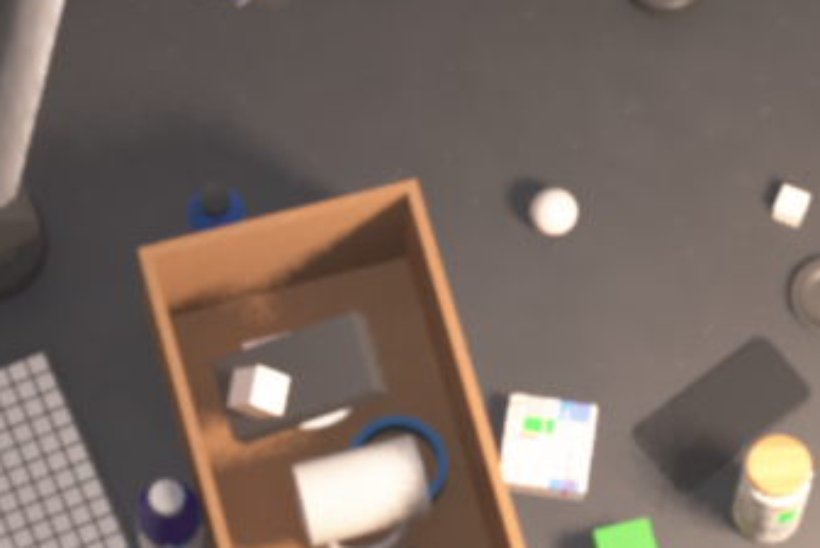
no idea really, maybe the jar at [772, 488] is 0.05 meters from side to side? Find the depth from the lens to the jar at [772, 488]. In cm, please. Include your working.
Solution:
Real span ≈ 5.9 cm
Edge pixels: (739, 481), (803, 496)
Apparent span = √((803 - 739)² + (496 - 481)²) = 66 px
Focal length ≈ 4810 px
Depth = focal length · real span / apparent span = 4810 · 5.9 / 66 = 430.0 cm
